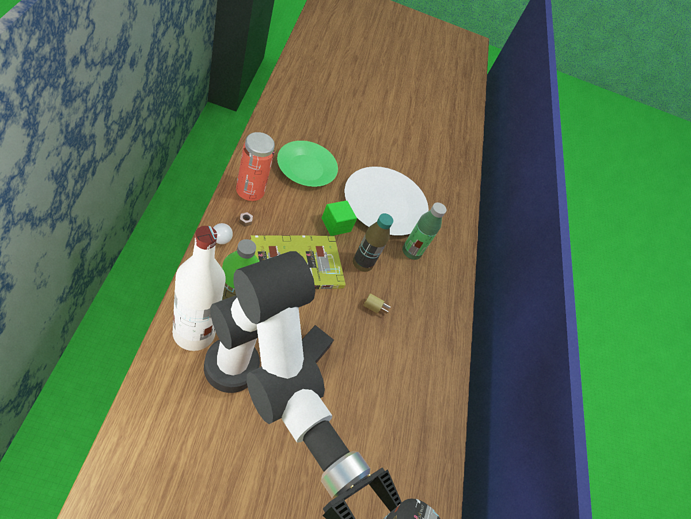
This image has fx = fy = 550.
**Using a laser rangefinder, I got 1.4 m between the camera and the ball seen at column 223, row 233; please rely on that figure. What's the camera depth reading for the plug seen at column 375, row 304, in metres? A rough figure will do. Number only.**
1.42

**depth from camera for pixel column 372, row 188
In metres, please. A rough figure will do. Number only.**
1.7

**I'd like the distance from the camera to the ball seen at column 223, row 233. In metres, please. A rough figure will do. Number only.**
1.4

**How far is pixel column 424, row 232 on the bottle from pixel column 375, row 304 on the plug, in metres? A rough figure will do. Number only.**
0.24

